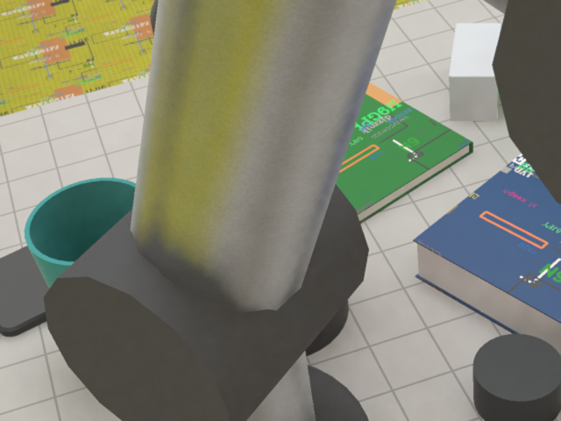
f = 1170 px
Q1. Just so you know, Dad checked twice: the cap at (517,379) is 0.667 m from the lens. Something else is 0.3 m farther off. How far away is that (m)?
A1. 0.967

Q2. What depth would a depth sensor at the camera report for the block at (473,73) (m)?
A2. 0.877

